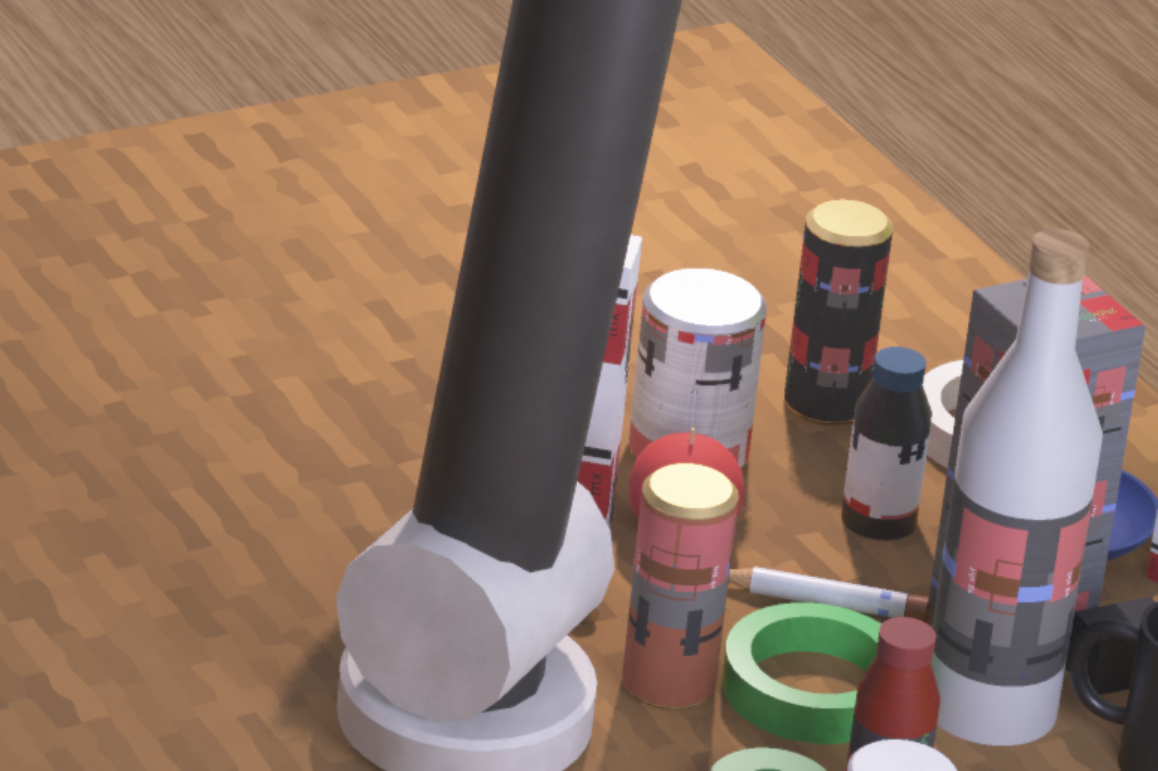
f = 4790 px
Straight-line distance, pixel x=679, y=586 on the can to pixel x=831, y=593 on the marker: 17 centimeters.
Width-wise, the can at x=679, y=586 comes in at 5 centimeters.
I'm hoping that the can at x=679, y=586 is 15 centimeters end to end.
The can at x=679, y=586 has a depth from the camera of 263 centimeters.
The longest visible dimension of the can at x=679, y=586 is 14 centimeters.
